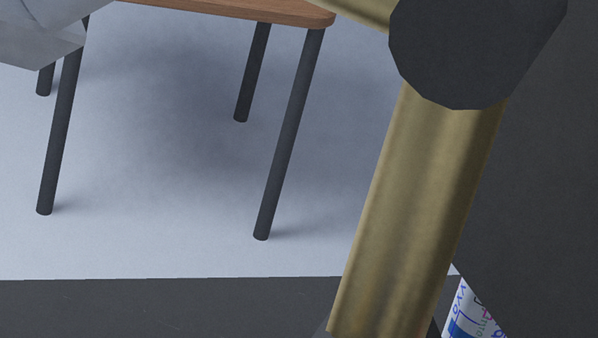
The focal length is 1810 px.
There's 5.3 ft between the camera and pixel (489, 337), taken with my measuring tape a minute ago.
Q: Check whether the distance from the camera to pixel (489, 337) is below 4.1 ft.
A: no
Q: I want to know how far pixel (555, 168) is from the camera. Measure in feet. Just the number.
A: 4.6
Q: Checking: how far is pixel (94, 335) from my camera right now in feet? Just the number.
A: 5.3
